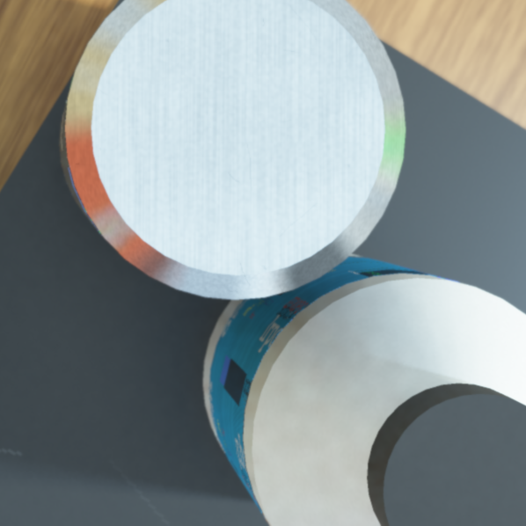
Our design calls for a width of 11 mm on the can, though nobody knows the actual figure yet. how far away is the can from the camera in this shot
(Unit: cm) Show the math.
Physical size ~ 5.3 cm
Endpoints: (114, 9), (354, 249)
Size in pixels = sqrt((354 - 114)**2 + (249 - 9)**2) = 339 px
Focal length ~ 1650 px
Depth = focal length * physical size / size in pixels = 1650 * 5.3 / 339 = 25.8 cm
